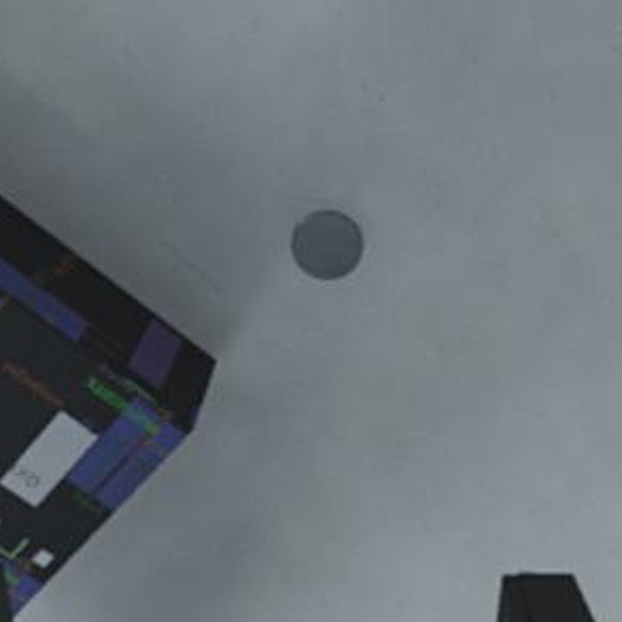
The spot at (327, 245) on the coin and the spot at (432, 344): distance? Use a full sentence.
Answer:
The Euclidean distance from the spot at (327, 245) on the coin to the spot at (432, 344) measures 4.2 centimetres.
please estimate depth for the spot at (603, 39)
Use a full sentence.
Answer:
The depth of the spot at (603, 39) is 21.1 centimetres.
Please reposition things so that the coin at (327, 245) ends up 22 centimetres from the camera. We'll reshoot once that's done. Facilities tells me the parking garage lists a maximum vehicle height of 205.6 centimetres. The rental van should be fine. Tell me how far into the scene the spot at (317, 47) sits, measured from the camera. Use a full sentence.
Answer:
Seen from the camera, the spot at (317, 47) lies at a depth of 21.5 centimetres.
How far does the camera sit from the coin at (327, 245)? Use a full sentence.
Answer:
Along the camera's viewing axis, the coin at (327, 245) is 23.4 centimetres out.
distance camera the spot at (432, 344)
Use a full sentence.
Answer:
The depth of the spot at (432, 344) is 24.6 centimetres.
